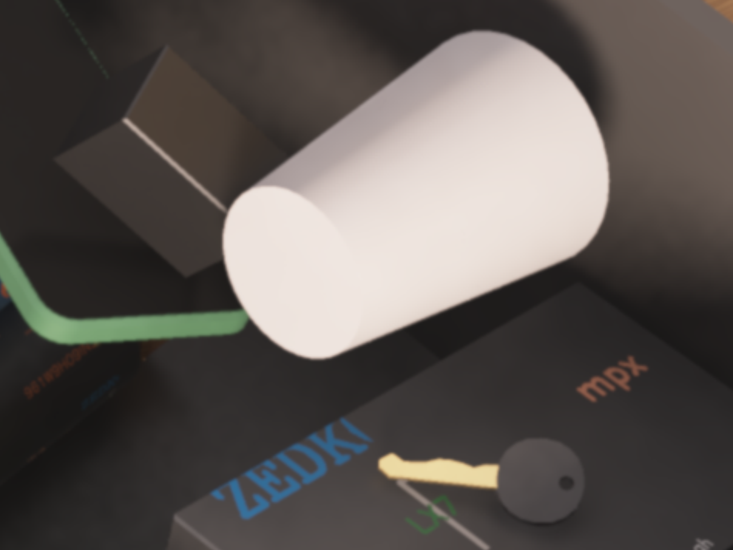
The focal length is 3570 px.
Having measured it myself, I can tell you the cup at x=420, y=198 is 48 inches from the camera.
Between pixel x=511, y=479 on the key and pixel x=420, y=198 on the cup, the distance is 5 inches.
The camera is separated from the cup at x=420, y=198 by 48 inches.
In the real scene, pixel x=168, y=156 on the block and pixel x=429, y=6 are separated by 7 inches, point to point.
